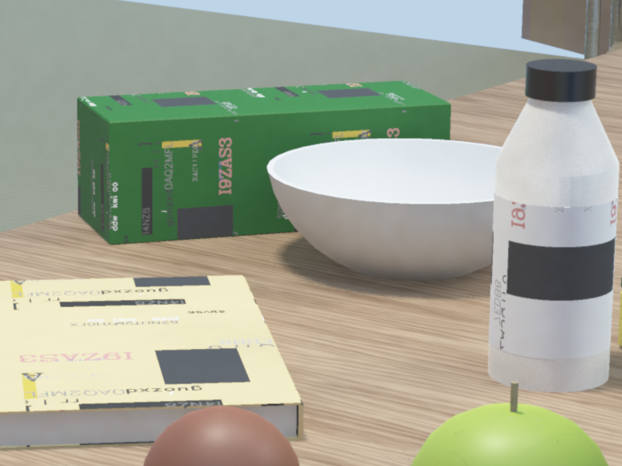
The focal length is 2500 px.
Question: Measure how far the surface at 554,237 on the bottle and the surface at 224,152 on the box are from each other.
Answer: About 29.9 centimetres

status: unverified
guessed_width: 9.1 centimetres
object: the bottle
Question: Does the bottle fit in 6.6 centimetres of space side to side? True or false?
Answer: True

